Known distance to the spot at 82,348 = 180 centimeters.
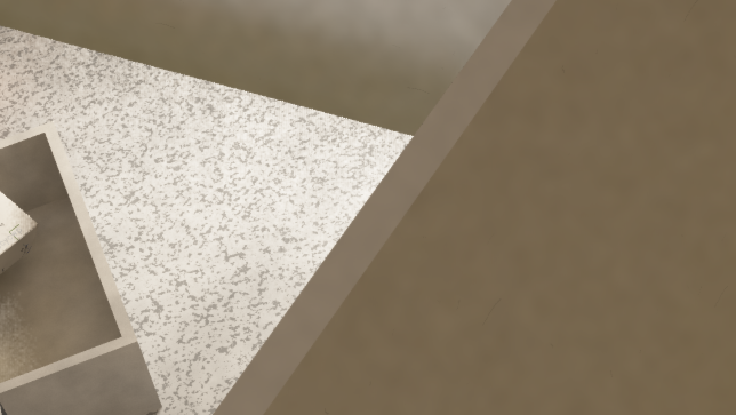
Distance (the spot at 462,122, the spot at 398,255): 7 centimeters
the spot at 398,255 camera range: 102.8 centimeters
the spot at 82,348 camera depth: 180 centimeters
